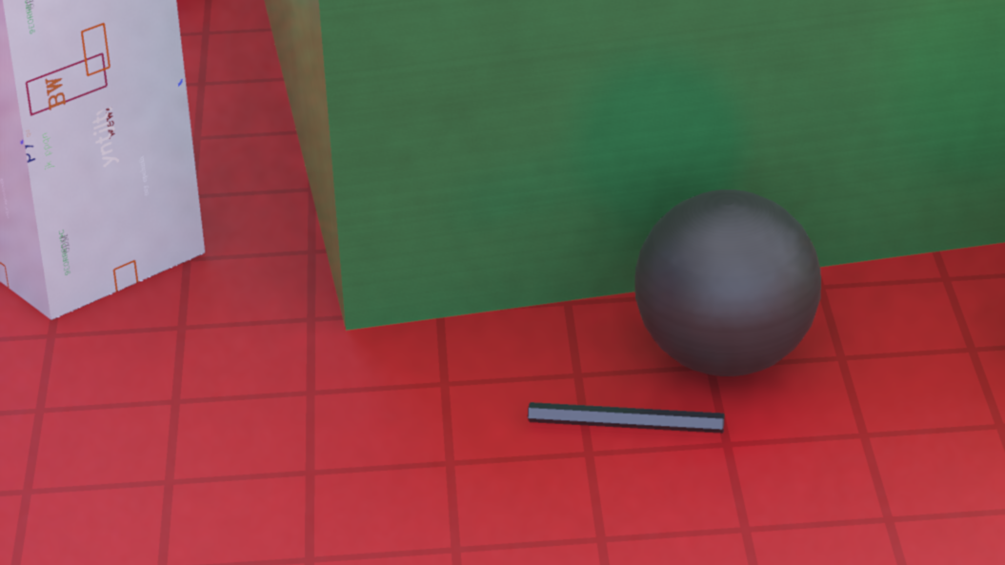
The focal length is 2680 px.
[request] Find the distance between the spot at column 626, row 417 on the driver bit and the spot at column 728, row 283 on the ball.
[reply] 6cm
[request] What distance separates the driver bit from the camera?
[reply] 93.8cm
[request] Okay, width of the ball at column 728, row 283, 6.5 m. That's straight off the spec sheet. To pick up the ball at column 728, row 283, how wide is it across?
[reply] It looks closer to 6.5cm, so I'd double-check that 6.5 m.
